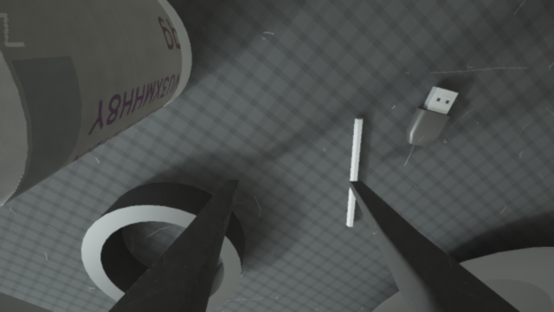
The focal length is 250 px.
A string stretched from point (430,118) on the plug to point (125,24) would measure 142 millimeters.
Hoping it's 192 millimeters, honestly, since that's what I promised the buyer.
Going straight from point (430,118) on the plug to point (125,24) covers 142 millimeters.
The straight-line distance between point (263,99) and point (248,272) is 136 millimeters.
